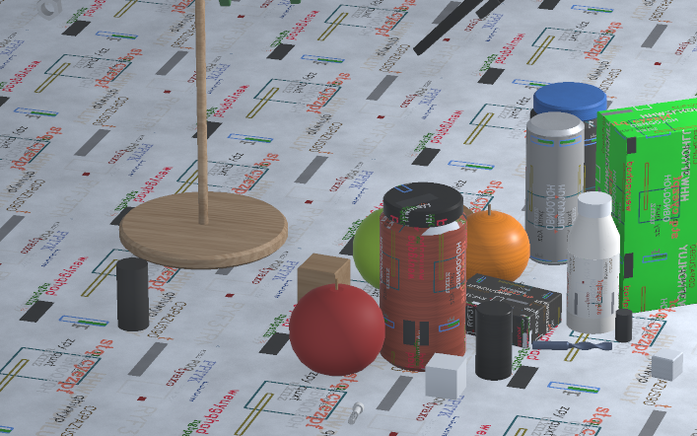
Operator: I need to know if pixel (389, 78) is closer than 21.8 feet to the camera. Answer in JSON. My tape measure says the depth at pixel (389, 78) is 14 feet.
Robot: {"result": true}
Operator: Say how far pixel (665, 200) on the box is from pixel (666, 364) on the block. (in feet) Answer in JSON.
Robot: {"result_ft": 0.6}
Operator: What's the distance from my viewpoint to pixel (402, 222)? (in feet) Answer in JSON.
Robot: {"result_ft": 11.8}
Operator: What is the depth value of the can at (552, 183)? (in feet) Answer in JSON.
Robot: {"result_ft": 12.5}
